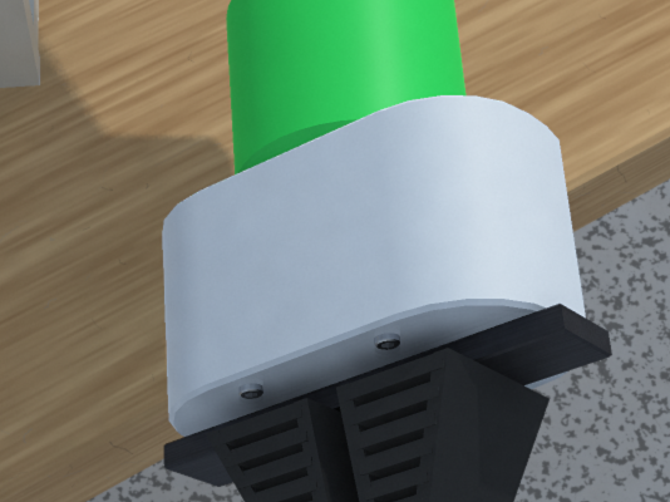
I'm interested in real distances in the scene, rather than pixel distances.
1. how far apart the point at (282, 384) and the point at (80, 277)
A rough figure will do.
roughly 0.17 m
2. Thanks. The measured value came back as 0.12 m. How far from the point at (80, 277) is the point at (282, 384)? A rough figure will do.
0.12 m
